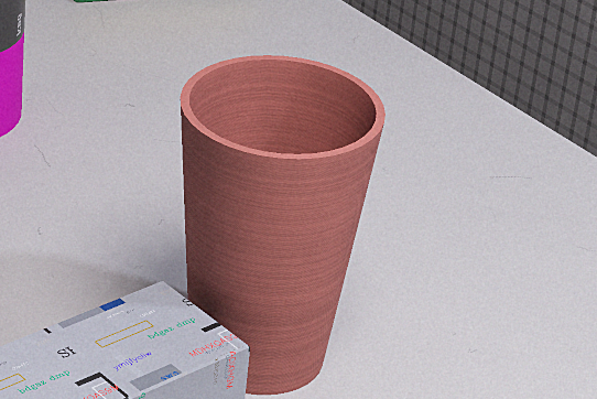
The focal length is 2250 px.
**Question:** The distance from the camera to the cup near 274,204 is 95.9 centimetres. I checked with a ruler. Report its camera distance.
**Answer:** 95.9 centimetres

